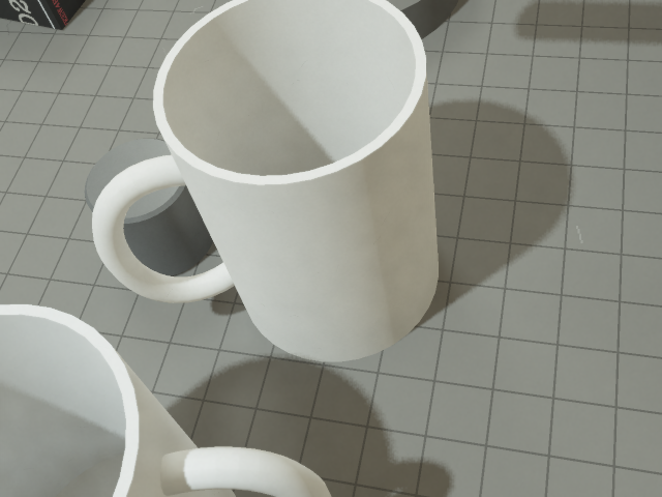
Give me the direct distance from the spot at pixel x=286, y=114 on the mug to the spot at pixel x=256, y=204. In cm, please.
~8.8cm.

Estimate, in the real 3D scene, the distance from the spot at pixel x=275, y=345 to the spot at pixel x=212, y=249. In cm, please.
~5.7cm.

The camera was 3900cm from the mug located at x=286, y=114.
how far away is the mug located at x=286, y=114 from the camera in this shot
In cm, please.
It looks closer to 30.2cm, so I'd double-check that 3900cm.

